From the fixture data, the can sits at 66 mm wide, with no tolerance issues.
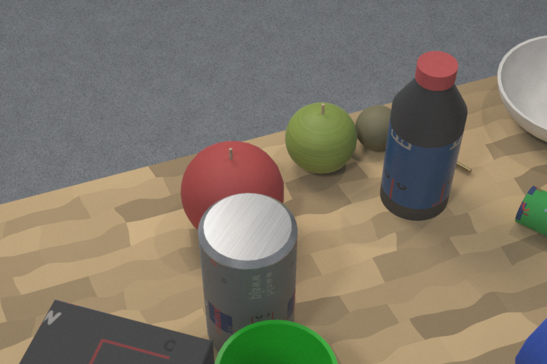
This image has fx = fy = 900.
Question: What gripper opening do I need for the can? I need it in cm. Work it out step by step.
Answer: Physical size ≈ 6.6 cm (given)
There's nothing to calculate: the width is 6.6 cm.
